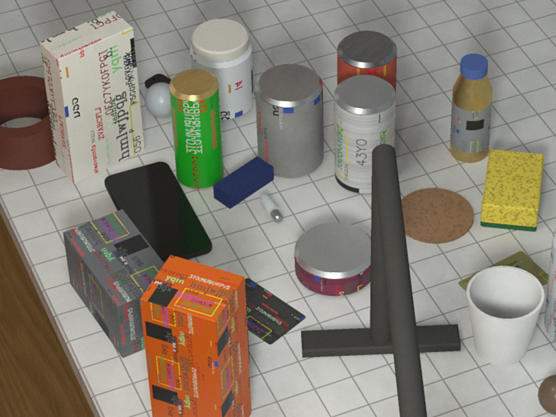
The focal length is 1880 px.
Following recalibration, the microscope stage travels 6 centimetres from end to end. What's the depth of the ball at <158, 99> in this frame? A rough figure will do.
~215 centimetres
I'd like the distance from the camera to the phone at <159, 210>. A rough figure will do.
~205 centimetres
